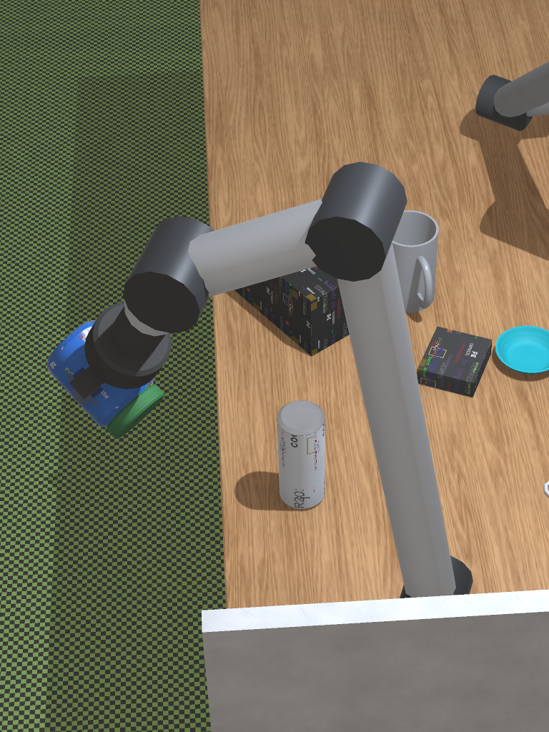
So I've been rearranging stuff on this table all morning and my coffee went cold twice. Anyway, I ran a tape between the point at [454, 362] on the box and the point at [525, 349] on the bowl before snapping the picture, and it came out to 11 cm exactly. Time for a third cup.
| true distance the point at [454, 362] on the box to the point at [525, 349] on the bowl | 11 cm |
